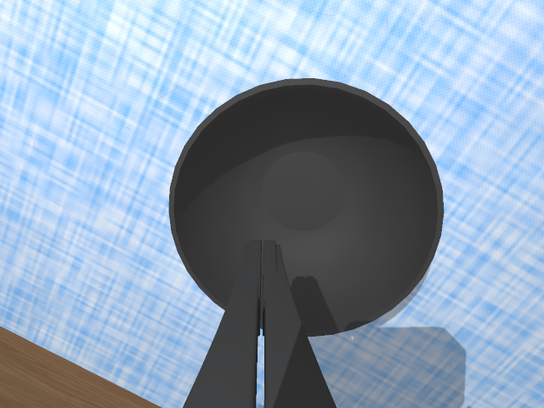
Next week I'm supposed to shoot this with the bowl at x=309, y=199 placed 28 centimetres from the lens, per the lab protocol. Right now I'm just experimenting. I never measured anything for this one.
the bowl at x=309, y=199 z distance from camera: 24.8 centimetres
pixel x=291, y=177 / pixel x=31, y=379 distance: 144.9 centimetres
